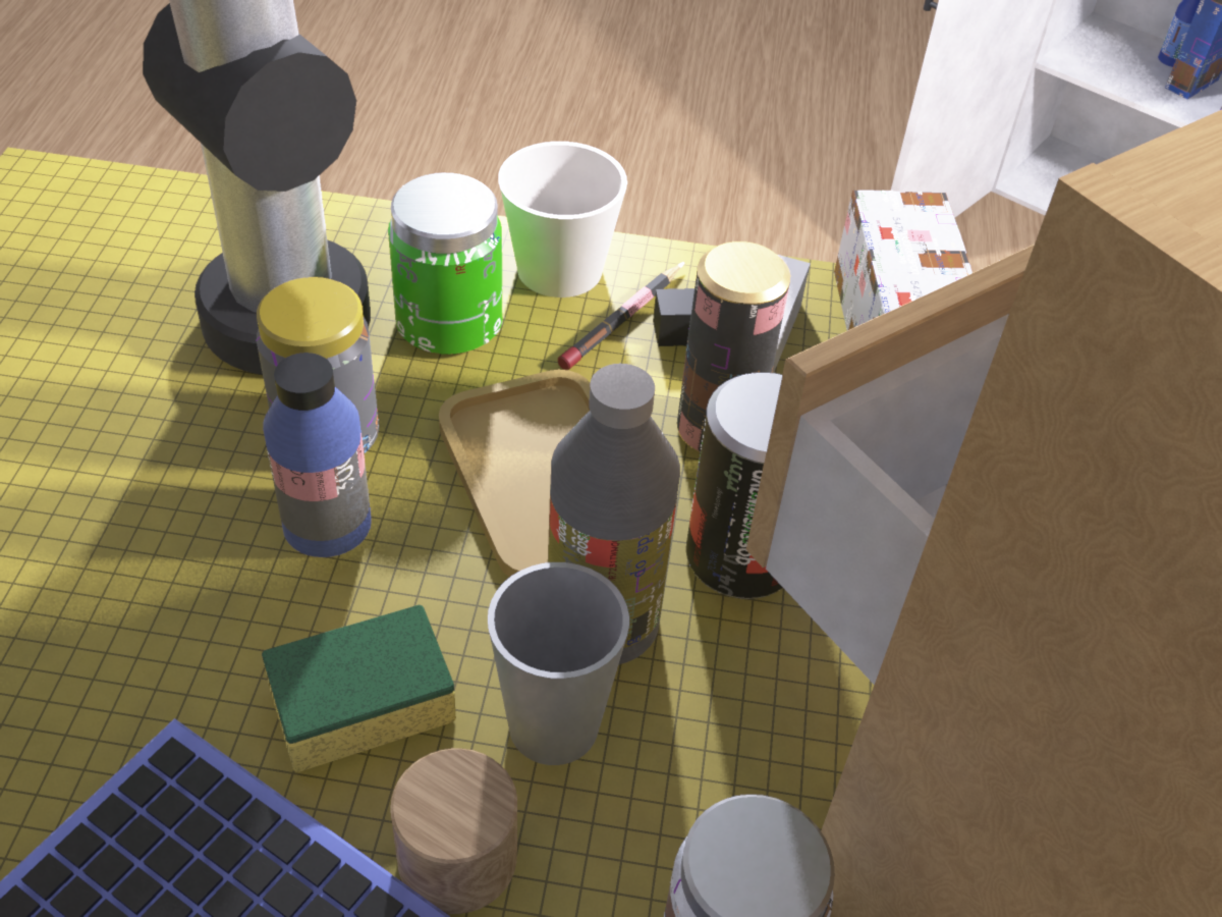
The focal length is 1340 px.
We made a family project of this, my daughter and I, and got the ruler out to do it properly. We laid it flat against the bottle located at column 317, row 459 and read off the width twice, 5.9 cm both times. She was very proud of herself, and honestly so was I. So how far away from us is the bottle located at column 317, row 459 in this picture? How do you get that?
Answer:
Actual size ≈ 5.9 cm (your figure)
Opposite edges: (270, 463), (361, 446)
Apparent size = √((361 - 270)² + (463 - 446)²) = 93 px
Depth = focal length · actual size / apparent size = 1340 · 5.9 / 93 = 85.0 cm
